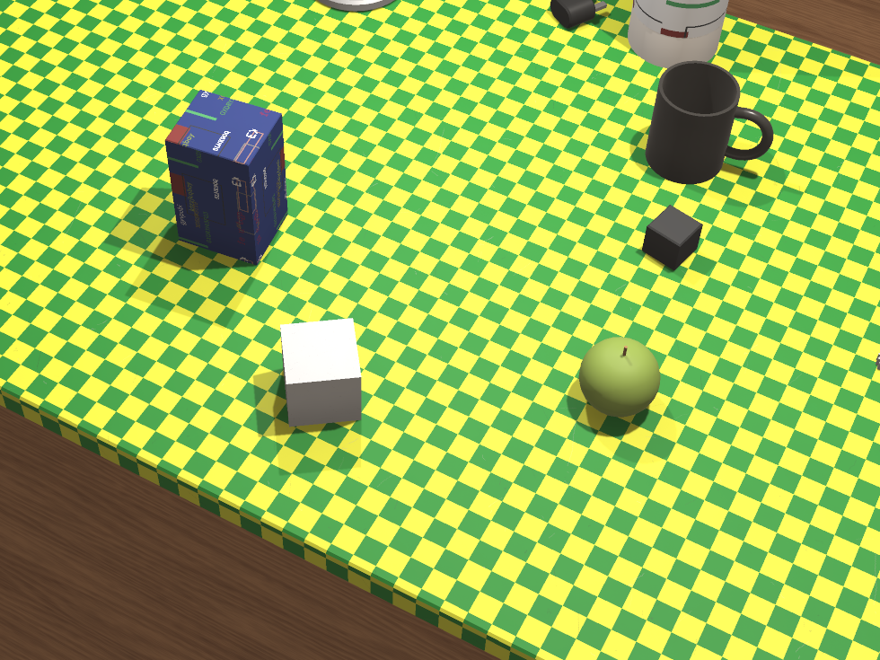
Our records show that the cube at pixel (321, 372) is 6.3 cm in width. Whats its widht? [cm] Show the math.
True span ≈ 6.3 cm (from the question)
There's nothing to calculate: the width is 6.3 cm.
